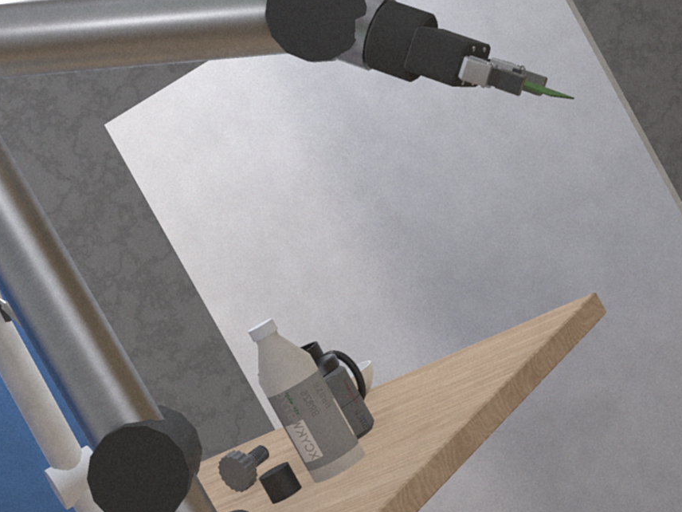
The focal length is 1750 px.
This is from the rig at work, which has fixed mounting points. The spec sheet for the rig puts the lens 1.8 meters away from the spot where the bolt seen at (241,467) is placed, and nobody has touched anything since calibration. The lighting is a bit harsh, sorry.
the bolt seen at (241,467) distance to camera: 1.8 meters.
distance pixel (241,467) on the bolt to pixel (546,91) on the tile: 0.6 meters.
